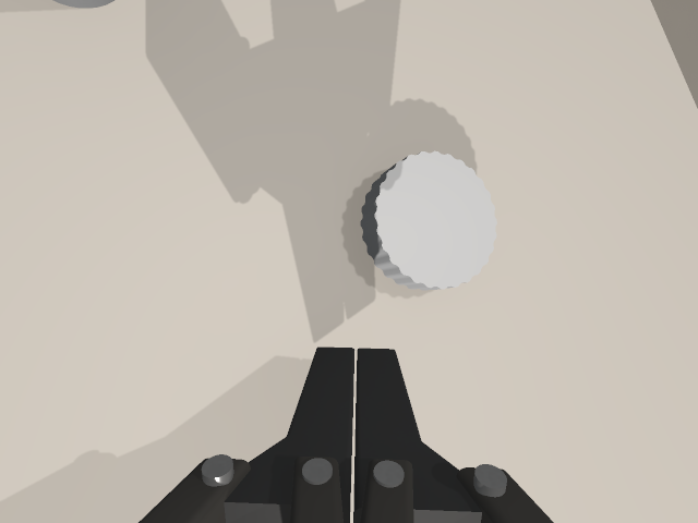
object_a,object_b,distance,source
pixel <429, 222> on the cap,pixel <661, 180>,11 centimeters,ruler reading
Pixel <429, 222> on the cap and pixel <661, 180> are 11 centimeters apart.
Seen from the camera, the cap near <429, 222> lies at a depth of 10 centimeters.
